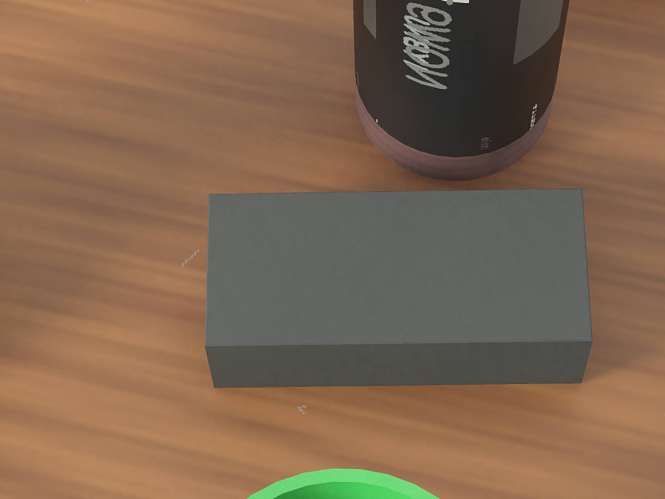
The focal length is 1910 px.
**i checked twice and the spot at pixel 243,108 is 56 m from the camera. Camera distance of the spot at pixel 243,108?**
It looks closer to 56 cm, so I'd double-check that 56 m.

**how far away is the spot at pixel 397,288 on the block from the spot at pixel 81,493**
10.1 cm.

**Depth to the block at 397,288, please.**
50 cm.

